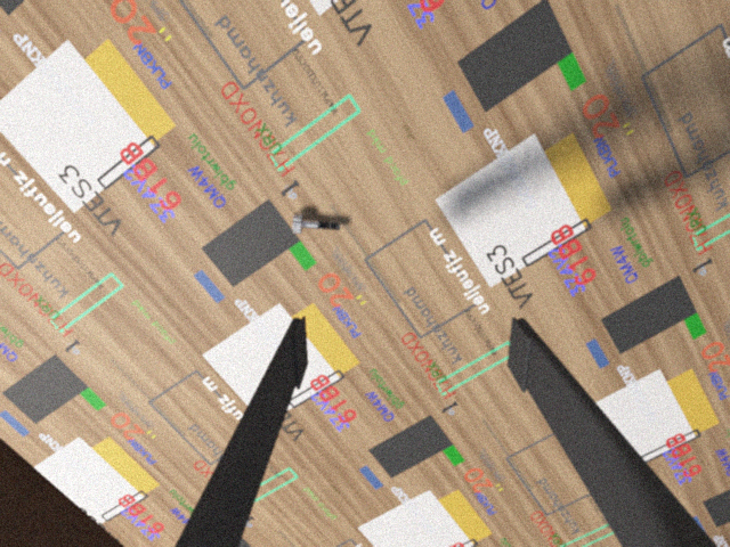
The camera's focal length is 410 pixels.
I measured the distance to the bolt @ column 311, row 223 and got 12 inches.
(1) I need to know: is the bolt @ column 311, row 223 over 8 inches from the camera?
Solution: Yep.
